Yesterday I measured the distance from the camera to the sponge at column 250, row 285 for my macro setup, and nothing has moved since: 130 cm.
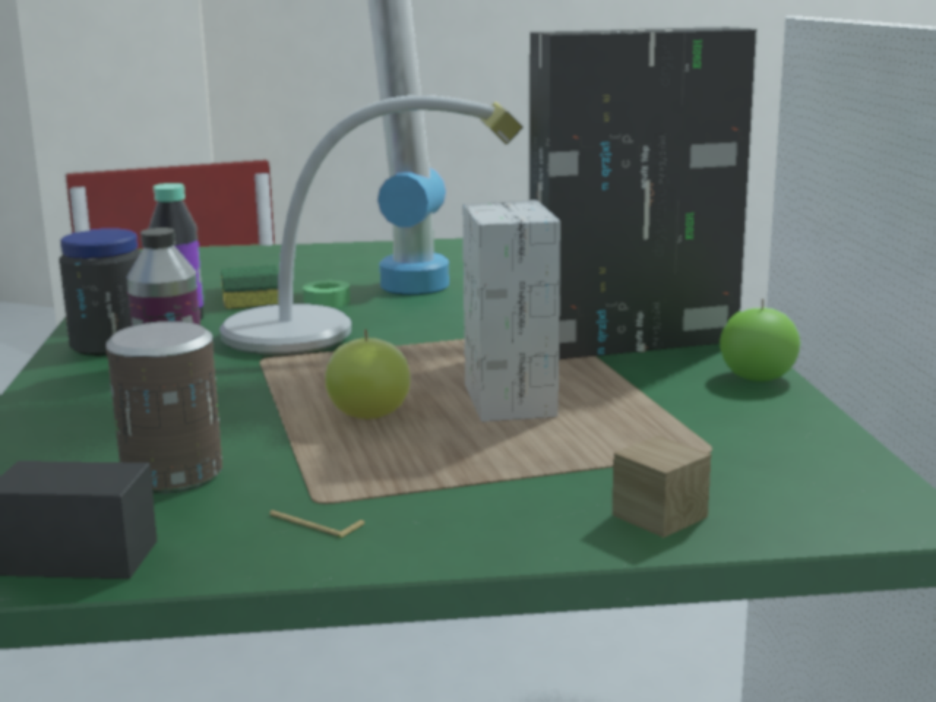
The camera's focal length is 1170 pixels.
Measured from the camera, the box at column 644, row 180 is 107.3 cm away.
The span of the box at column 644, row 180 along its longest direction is 29.5 cm.
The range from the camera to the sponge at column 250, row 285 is 130 cm.
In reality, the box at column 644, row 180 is 20.5 cm wide.
